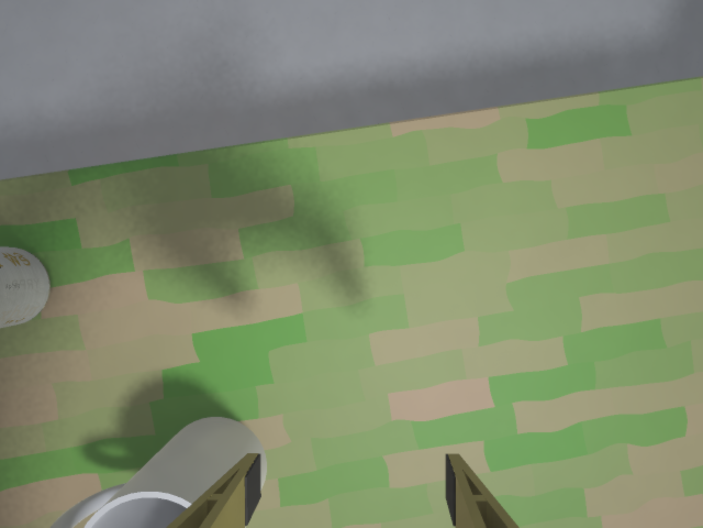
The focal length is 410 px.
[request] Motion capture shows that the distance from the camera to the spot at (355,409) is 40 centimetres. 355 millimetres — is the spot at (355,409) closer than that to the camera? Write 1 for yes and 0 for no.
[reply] 0
